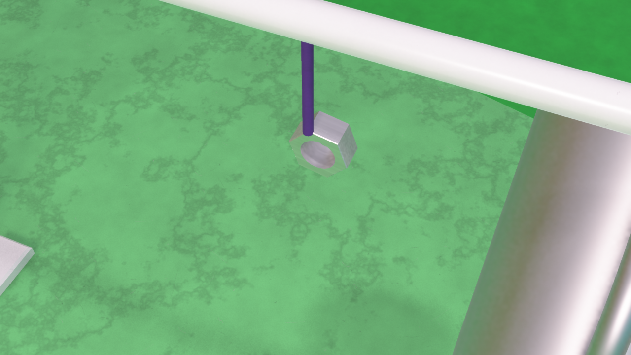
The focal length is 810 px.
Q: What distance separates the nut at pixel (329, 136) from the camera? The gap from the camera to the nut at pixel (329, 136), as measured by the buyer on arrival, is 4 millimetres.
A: I think there's been a mix-up: it looks like 270 millimetres, not 4 millimetres.
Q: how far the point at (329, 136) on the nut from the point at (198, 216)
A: approximately 413 millimetres
